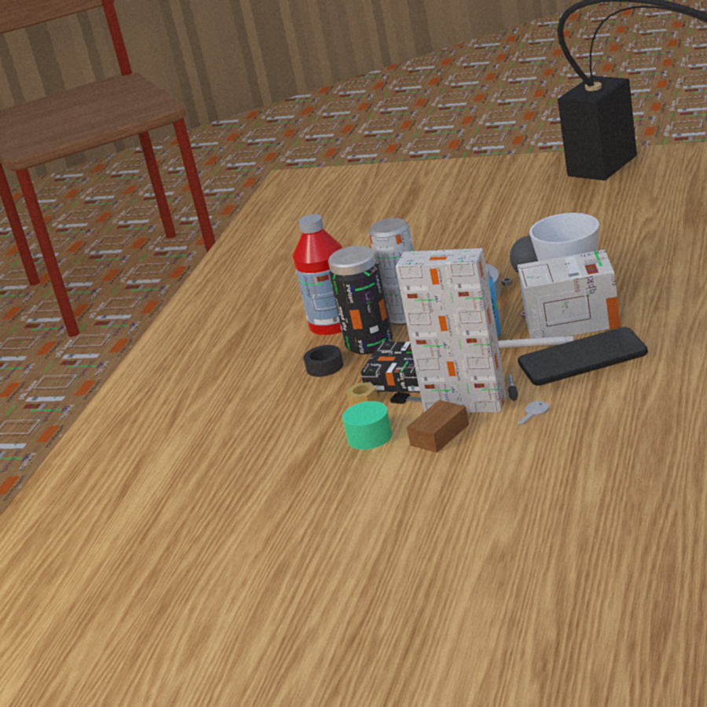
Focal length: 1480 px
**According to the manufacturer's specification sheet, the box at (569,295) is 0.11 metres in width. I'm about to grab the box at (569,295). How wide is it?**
0.11 metres

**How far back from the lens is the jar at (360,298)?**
1.78 metres

